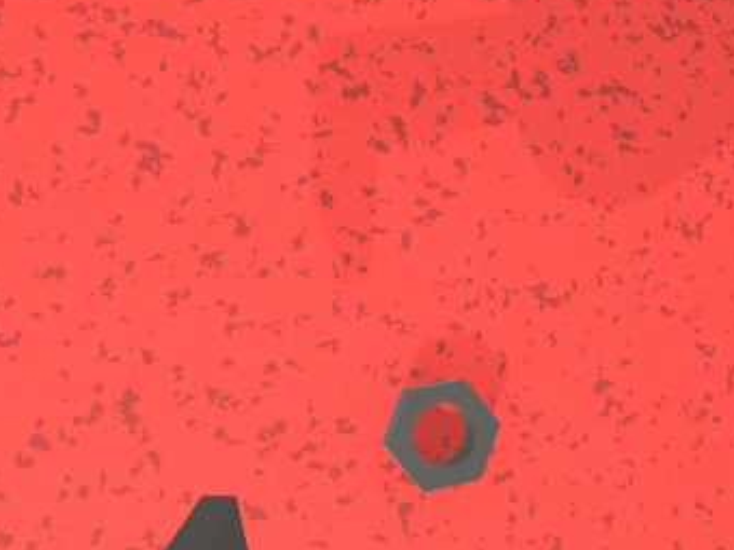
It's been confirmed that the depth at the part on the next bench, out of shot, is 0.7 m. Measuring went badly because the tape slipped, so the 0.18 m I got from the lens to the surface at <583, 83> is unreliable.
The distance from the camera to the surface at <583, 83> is 0.219 m.
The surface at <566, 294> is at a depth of 0.21 m.
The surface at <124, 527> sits 0.195 m from the camera.
